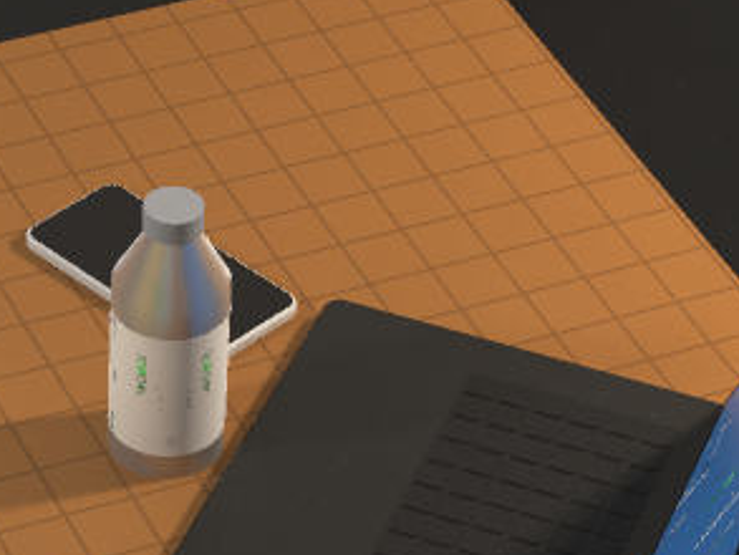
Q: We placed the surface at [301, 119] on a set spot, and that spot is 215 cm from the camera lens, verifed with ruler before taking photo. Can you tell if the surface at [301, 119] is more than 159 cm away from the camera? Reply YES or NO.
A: YES
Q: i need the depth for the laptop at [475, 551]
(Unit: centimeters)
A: 189 cm
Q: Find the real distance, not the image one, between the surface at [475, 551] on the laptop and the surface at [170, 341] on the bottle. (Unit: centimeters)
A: 16 cm
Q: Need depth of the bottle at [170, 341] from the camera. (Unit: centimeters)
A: 189 cm
